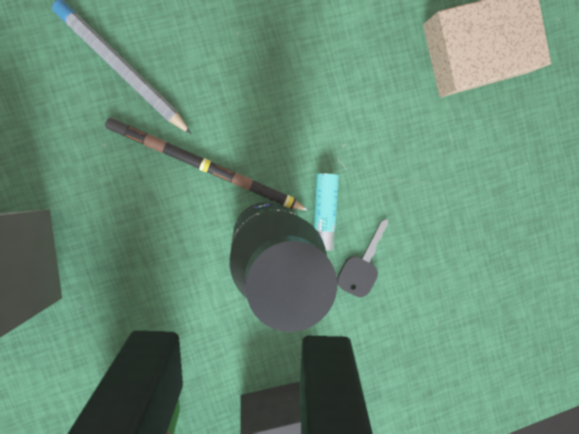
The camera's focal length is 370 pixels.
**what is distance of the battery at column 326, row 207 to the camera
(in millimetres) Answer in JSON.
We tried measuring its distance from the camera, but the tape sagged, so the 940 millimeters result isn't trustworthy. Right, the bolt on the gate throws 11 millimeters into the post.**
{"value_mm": 241}

